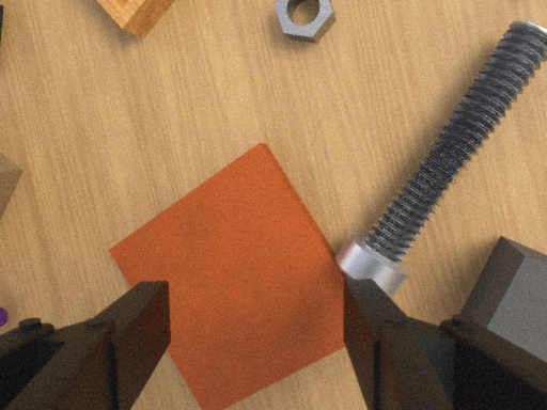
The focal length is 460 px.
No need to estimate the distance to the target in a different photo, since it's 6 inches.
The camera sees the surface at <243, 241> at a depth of 7 inches.
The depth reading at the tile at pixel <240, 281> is 7 inches.
